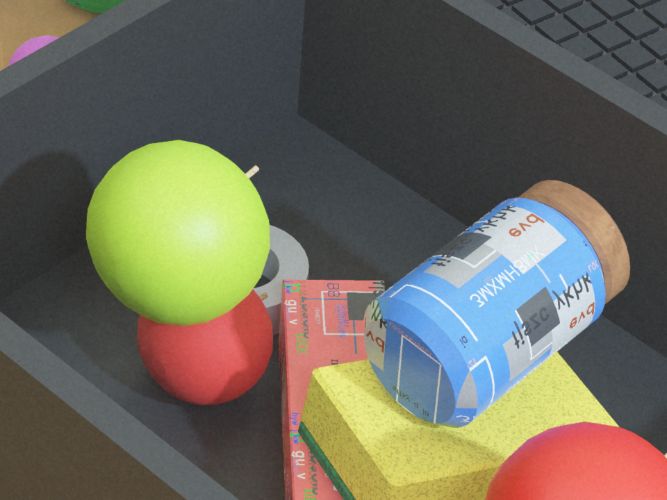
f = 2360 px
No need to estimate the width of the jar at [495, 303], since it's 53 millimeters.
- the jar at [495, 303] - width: 53 millimeters.
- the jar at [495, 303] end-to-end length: 101 millimeters.
